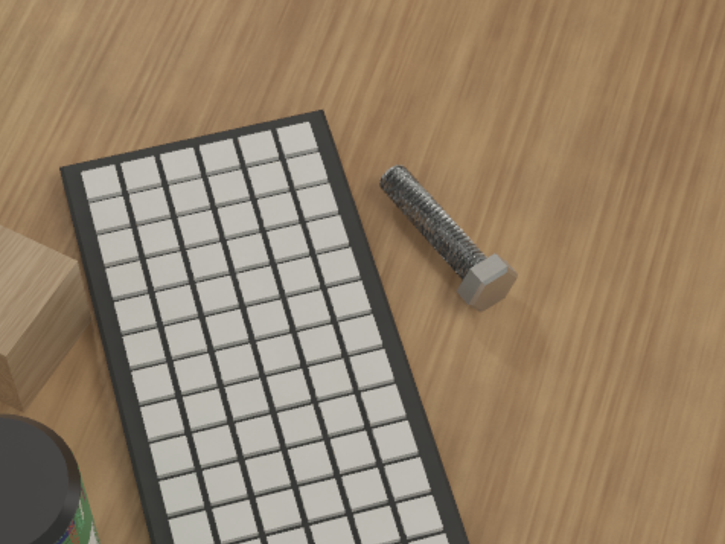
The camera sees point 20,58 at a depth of 0.985m.
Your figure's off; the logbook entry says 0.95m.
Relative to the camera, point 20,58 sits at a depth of 0.95m.
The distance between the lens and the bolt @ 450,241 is 0.866m.
